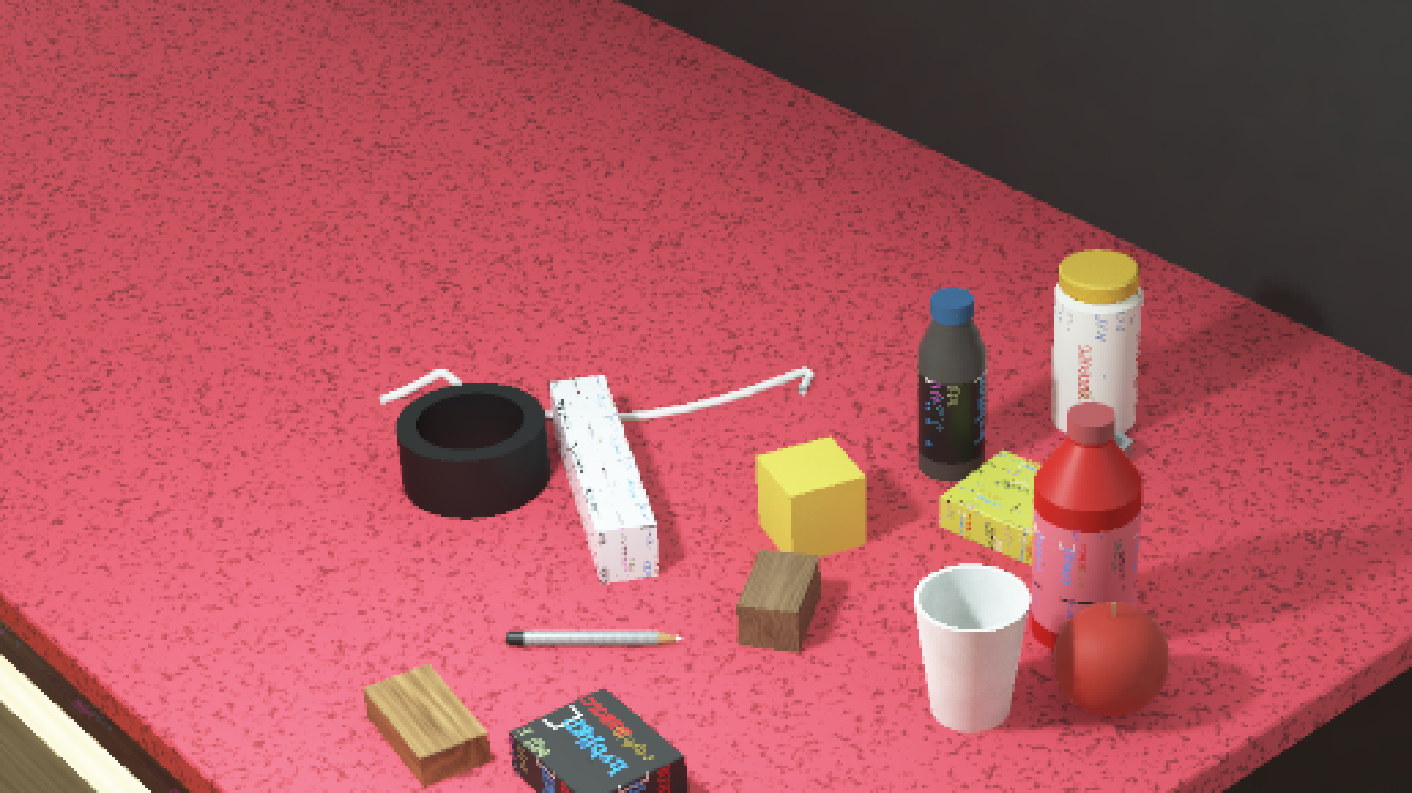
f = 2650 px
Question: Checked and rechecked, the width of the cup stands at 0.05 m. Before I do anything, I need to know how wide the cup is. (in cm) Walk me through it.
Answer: True span = 5.0 cm (as stated)
So the width is 5.0 cm.
